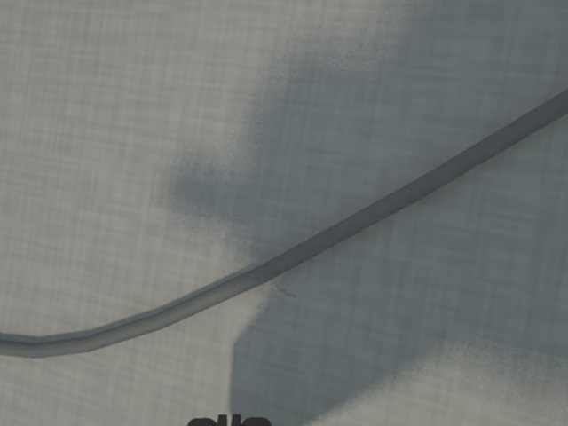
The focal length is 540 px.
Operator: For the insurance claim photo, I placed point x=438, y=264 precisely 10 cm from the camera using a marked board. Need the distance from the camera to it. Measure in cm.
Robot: 10 cm.
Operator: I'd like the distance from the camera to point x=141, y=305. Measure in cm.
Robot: 12.1 cm.
